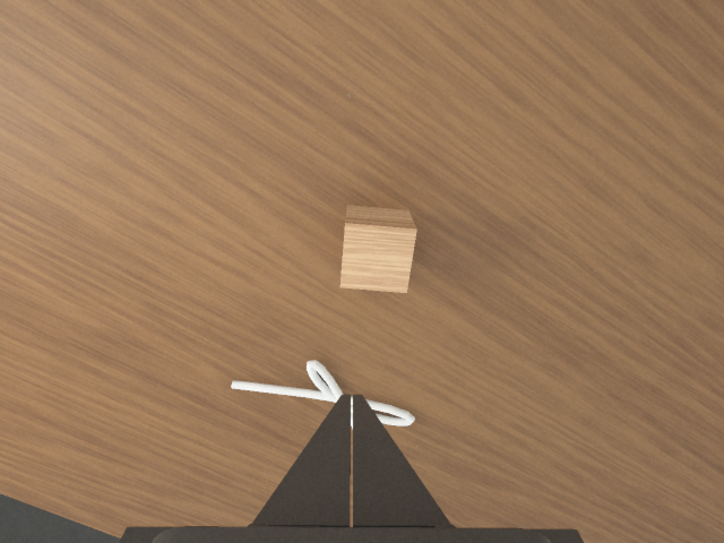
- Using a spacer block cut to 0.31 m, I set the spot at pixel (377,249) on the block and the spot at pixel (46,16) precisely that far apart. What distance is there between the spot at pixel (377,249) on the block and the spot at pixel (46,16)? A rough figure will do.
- From what you told me, 0.31 m.
